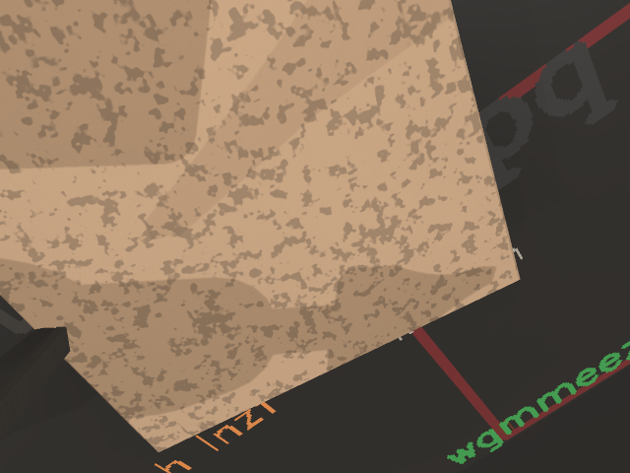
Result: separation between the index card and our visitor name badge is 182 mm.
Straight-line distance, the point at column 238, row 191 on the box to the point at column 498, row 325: 119 mm.
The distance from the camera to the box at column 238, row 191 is 121 mm.
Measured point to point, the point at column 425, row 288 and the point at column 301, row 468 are 105 mm apart.
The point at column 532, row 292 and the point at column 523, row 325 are 15 mm apart.
